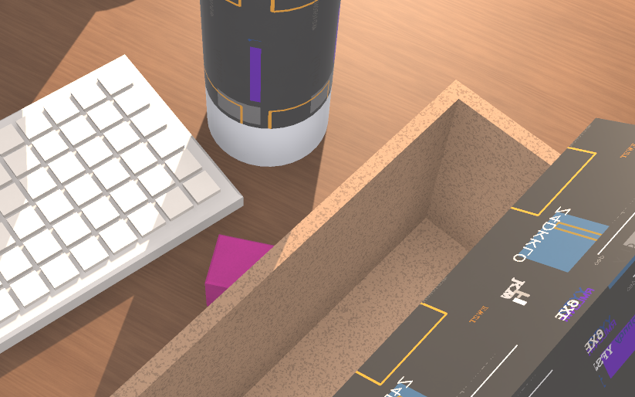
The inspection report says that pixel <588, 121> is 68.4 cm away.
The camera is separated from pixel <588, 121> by 68.4 cm.
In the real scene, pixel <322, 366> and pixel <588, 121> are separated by 24.1 cm, point to point.
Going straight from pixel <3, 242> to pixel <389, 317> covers 22.1 cm.
